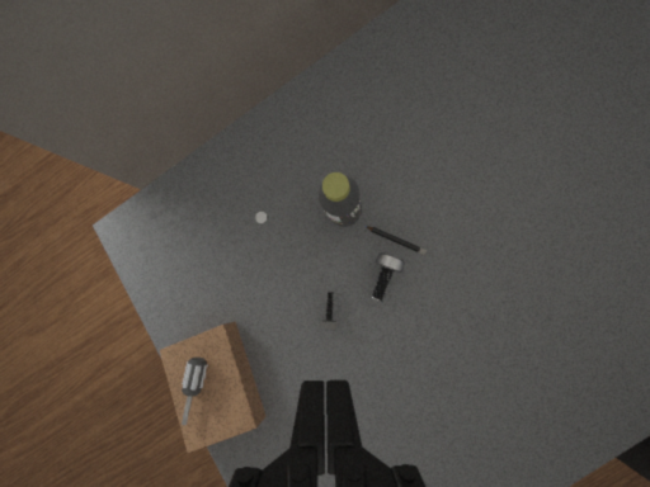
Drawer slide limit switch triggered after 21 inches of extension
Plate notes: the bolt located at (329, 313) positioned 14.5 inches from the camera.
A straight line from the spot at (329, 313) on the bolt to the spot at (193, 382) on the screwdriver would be 6.5 inches long.
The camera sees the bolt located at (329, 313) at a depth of 14.5 inches.
